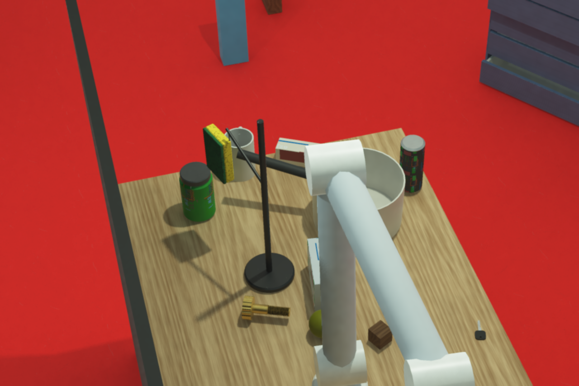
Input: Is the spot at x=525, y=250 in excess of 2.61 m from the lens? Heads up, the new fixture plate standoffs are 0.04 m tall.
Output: Yes.
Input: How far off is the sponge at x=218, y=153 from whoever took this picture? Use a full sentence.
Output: The depth at the sponge at x=218, y=153 is 2.29 m.
